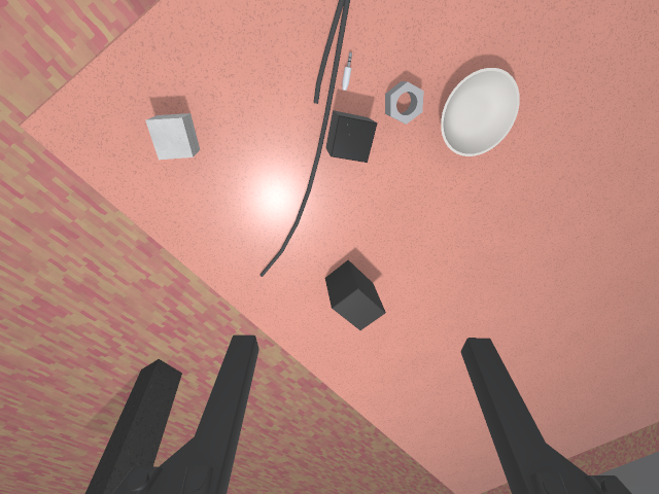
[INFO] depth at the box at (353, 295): 0.411 m.
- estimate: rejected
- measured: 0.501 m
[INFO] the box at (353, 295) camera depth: 0.501 m.
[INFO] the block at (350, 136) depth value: 0.399 m.
